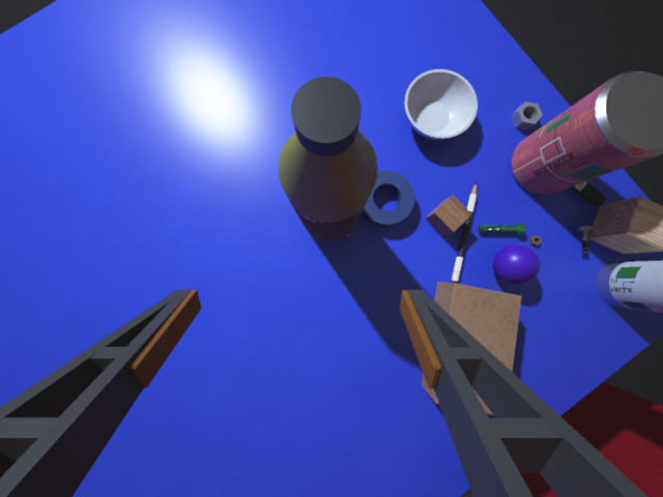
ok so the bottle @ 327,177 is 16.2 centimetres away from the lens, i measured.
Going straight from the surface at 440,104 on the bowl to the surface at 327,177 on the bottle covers 30.4 centimetres.
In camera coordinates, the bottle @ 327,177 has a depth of 16.2 centimetres.
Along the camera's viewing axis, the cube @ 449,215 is 32.6 centimetres out.
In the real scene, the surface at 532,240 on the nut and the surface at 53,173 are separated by 65.9 centimetres, point to point.
